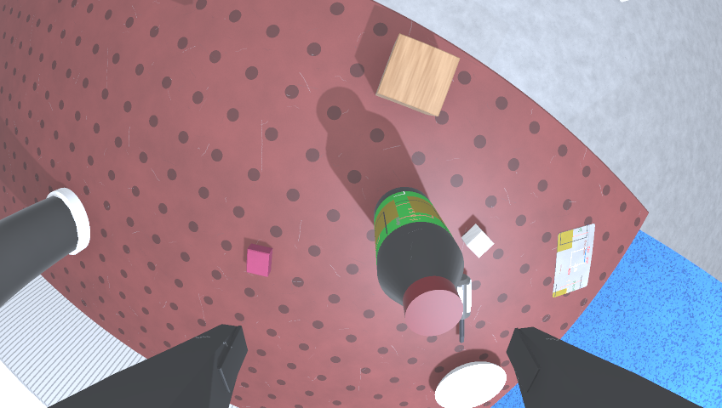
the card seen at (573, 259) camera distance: 29.7 cm.
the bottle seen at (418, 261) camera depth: 16.6 cm.
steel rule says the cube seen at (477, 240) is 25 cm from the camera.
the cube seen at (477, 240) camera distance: 25 cm.
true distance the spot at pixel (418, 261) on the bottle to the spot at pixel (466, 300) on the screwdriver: 14.6 cm.
